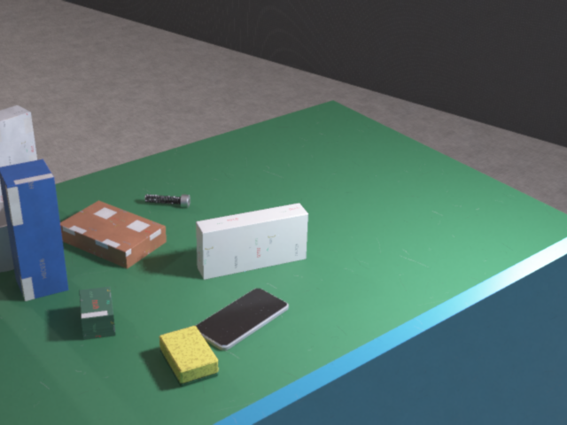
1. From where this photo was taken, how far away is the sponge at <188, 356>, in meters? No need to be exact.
Around 1.2 m.
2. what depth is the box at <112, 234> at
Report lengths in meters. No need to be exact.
1.46 m, roughly.
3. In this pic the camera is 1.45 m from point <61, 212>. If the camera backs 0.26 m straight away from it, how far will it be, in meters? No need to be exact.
It works out to 1.71 m.
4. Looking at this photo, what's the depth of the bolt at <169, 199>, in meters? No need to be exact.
The depth is 1.47 m.
